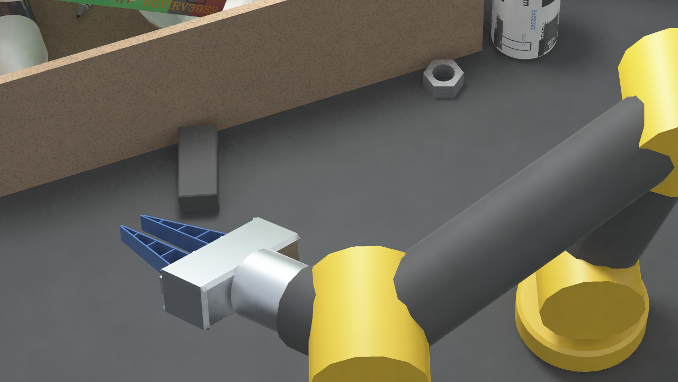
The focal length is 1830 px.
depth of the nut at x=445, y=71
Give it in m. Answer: 2.03 m.
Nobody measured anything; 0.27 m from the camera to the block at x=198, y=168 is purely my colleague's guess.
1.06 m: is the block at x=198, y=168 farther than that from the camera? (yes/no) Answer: Yes.
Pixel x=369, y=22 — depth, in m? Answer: 1.95 m.
